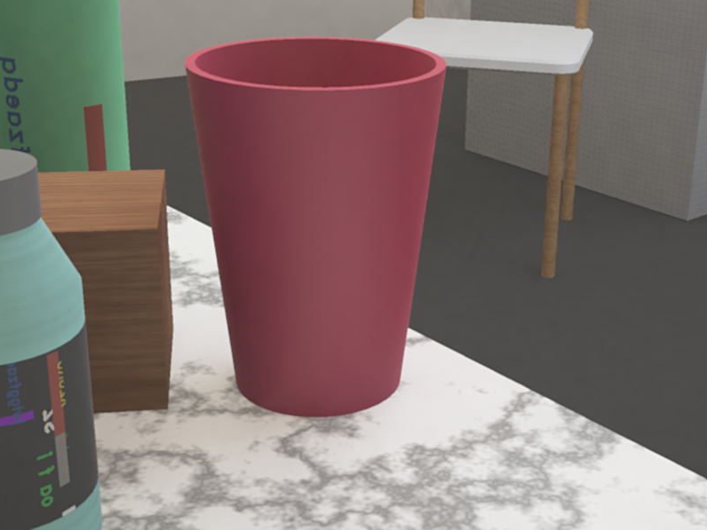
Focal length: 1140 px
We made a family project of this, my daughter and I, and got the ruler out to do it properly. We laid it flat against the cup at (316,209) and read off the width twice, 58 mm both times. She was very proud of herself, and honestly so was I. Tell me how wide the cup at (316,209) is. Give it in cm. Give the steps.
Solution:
True span ≈ 5.8 cm (your figure)
Answer: 5.8 cm
